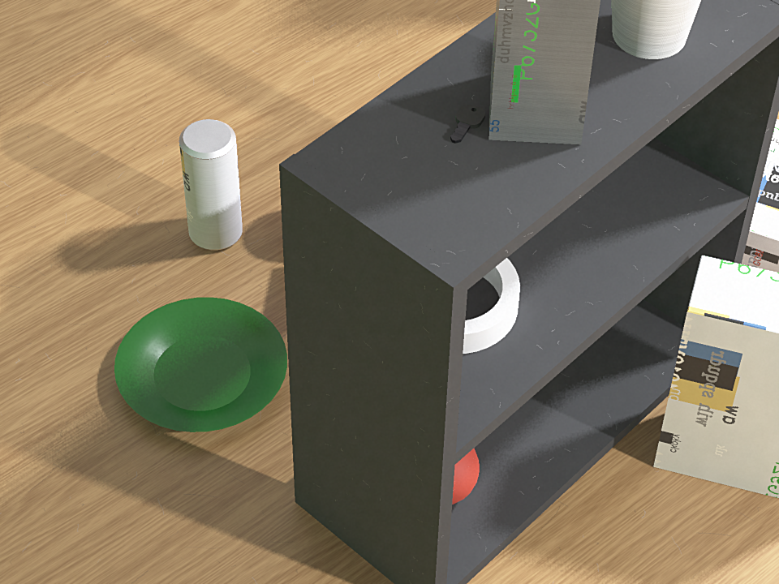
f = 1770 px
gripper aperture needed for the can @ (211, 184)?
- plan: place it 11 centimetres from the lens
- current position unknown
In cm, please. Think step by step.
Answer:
Distance from the camera ~ 168.7 cm
Edges: (184, 186), (238, 182)
Size in pixels = sqrt((238 - 184)**2 + (186 - 182)**2) = 54 px
Real size = distance from the camera * size in pixels / focal length = 168.7 * 54 / 1770 = 5.1 cm
